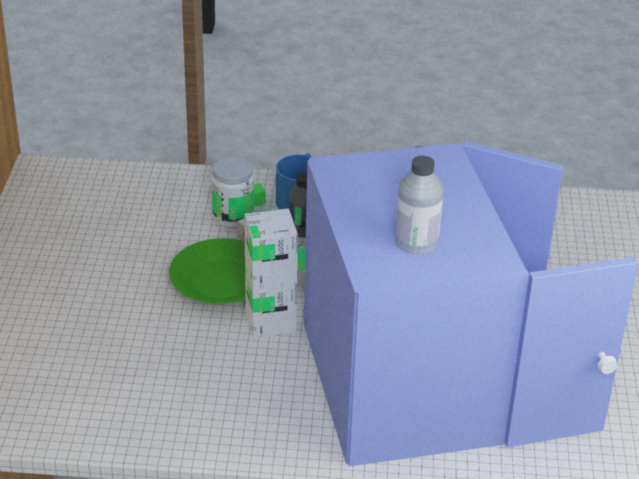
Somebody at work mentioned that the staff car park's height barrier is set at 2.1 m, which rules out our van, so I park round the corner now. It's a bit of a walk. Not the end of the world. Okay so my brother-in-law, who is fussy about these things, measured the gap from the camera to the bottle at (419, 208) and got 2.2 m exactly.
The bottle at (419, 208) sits 2.2 m from the camera.
